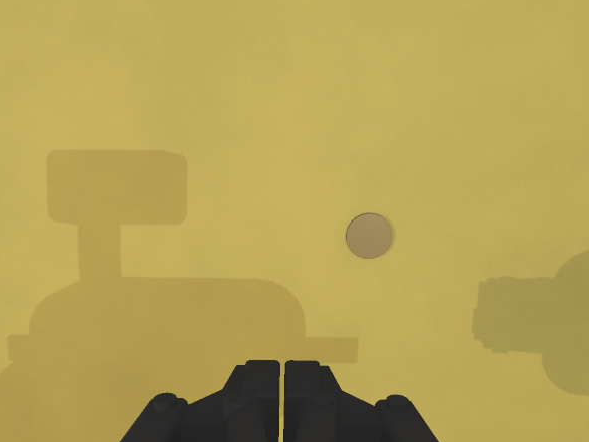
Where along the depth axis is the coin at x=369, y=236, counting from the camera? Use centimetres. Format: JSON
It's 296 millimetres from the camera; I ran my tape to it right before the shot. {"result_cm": 29.6}
